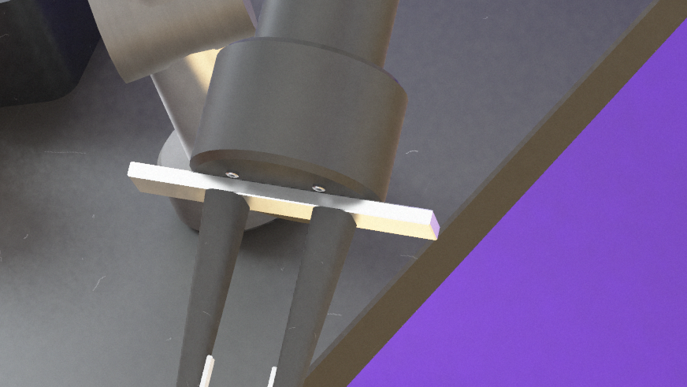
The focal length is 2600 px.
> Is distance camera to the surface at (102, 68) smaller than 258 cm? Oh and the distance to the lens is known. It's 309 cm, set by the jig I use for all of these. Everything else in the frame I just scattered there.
no
